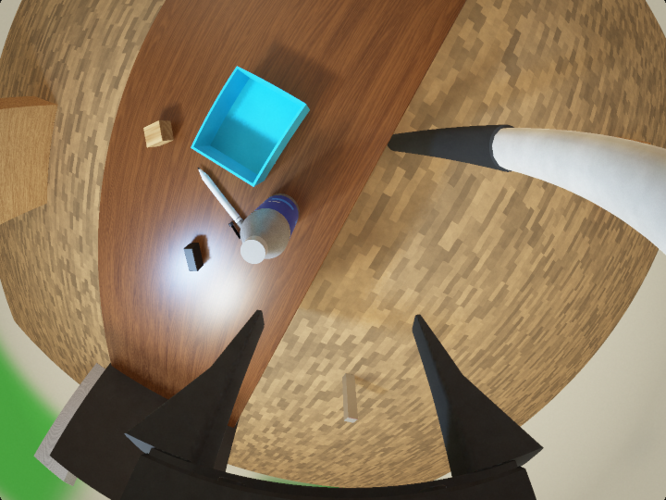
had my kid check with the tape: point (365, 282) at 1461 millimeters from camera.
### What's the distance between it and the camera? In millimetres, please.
1461

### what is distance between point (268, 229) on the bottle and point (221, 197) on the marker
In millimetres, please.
167

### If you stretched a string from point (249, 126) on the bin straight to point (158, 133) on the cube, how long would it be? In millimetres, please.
158

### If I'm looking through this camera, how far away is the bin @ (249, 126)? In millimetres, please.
361

